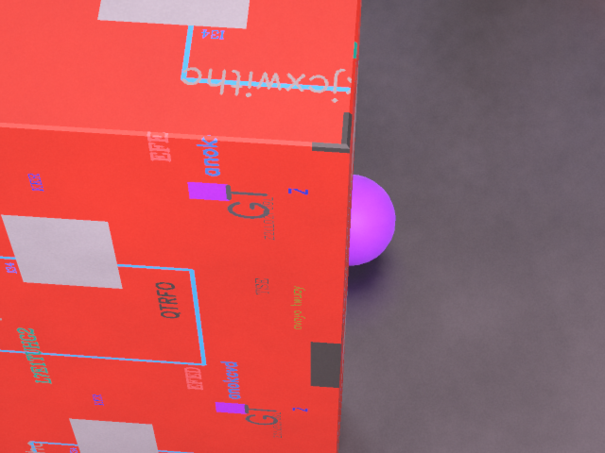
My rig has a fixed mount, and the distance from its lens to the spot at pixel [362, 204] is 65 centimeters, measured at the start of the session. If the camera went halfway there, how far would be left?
32.5 centimeters.
